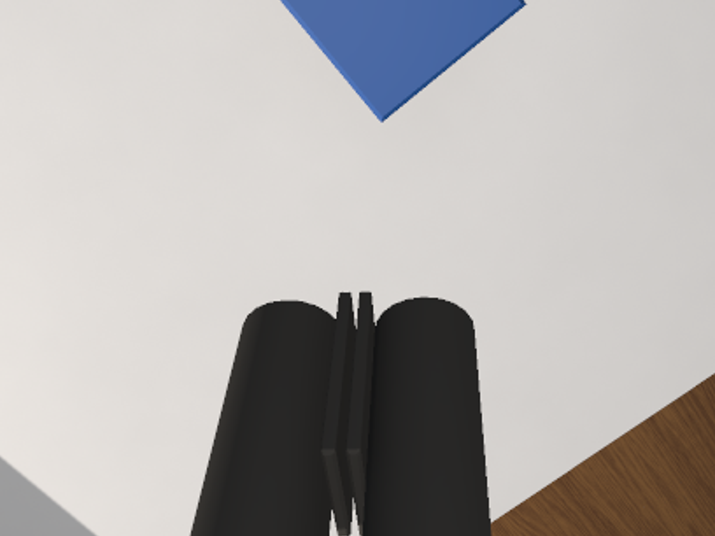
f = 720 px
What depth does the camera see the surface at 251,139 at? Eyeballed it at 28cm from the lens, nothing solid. The surface at 251,139 has a depth from the camera of 24.5cm.
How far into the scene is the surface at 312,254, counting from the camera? Along the camera's viewing axis, the surface at 312,254 is 26.3cm out.
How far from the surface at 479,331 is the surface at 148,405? Measured point to point, the surface at 148,405 and the surface at 479,331 are 12.8cm apart.
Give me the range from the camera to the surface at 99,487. Measured from the camera, the surface at 99,487 is 29.4cm away.
